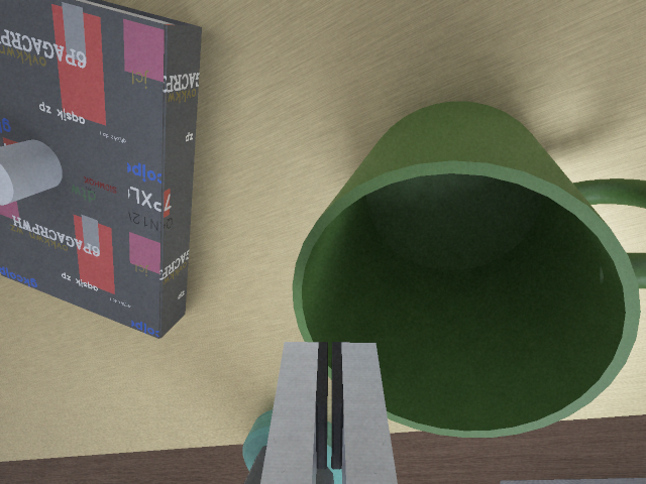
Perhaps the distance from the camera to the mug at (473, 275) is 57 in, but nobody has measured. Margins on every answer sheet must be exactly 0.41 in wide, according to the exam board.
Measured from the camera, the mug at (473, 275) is 8 in away.
